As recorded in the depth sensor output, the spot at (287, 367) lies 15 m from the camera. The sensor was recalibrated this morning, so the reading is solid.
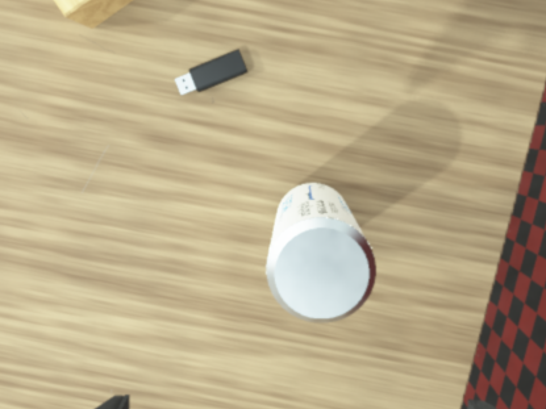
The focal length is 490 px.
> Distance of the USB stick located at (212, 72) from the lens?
13.4 in
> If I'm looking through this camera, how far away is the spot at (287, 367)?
Roughly 15.3 in. The 15 m figure must have the wrong number or unit.
